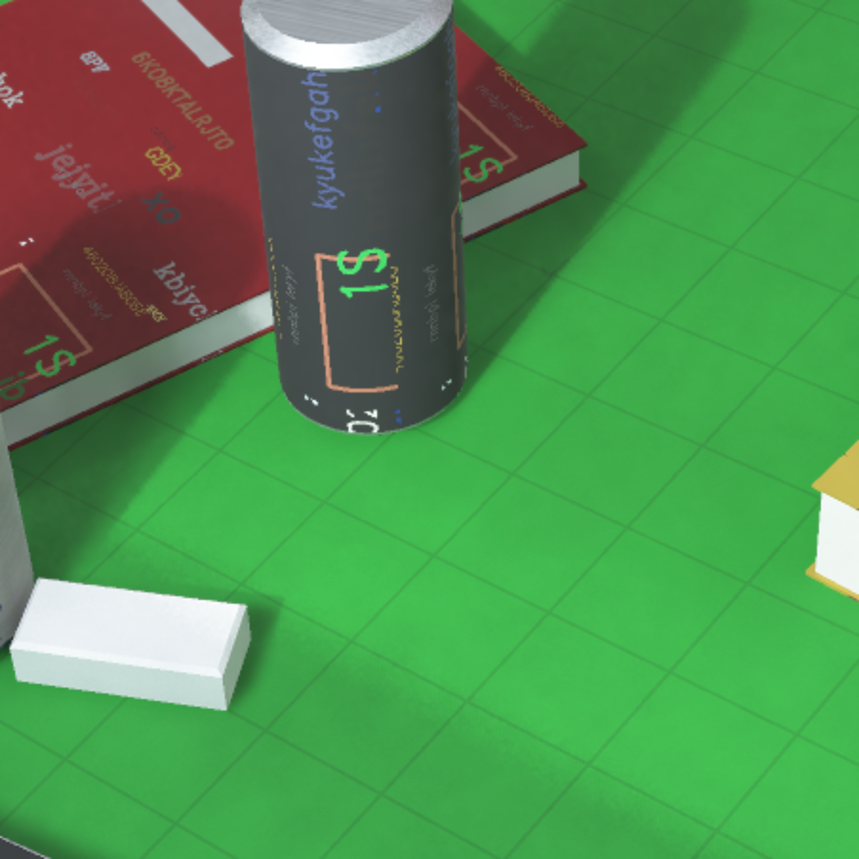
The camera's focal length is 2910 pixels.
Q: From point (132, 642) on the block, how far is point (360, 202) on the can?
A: 13 cm
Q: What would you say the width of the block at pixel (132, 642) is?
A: 3 cm
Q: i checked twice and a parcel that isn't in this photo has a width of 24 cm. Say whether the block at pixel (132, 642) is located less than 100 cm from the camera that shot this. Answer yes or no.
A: yes
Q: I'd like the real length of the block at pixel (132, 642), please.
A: 6 cm
